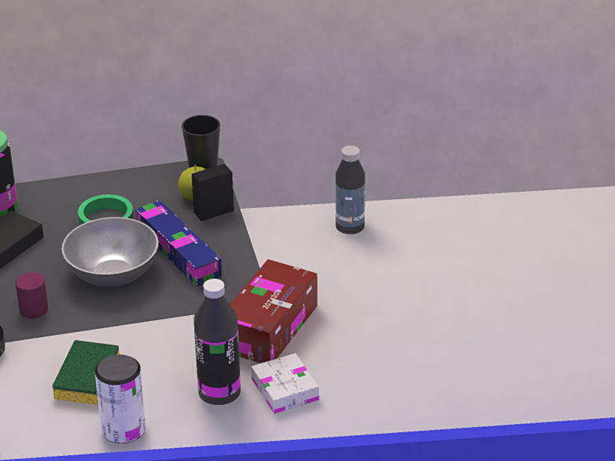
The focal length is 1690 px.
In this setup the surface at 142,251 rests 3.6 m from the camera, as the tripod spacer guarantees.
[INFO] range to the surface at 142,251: 3.6 m
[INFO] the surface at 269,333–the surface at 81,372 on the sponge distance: 0.4 m
